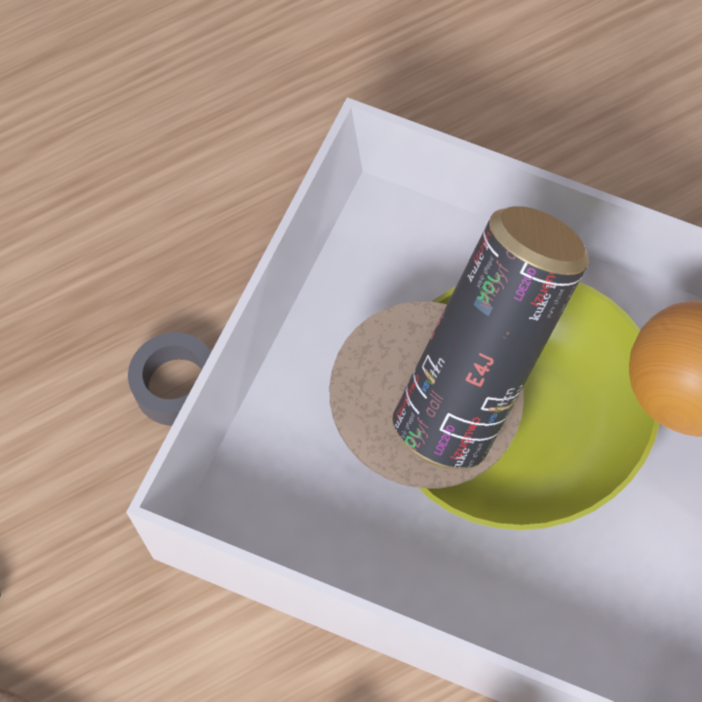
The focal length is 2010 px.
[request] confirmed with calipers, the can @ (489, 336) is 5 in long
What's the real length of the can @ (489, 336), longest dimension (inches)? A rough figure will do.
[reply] 5 in.
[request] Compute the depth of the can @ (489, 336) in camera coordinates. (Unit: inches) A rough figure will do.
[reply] 35 in.
